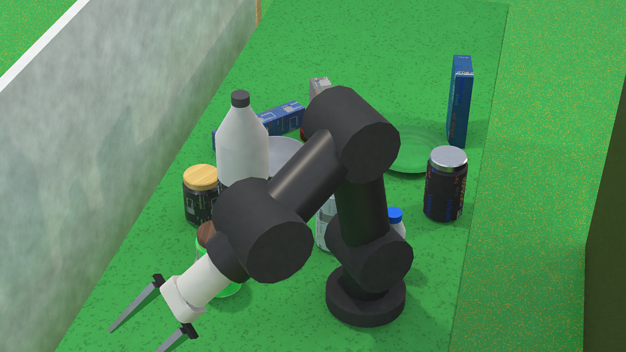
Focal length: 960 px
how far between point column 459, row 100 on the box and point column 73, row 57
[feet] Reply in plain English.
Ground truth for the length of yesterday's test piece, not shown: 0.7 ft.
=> Looks like 2.4 ft.
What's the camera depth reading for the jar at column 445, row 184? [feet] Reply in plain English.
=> Its depth is about 5.6 ft.
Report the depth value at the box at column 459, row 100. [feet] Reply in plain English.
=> 6.2 ft, roughly.
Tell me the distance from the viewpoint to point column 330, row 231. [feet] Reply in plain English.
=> It's roughly 5 ft from the lens.
